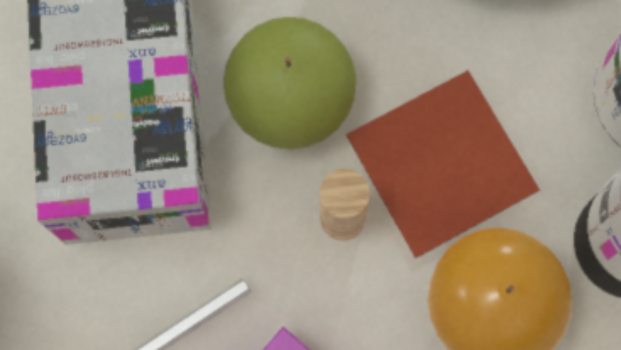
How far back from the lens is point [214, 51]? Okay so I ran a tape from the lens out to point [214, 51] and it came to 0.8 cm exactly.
0.8 cm can't be right. It looks like about 70.9 cm.
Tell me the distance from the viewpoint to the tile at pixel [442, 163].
About 69 cm
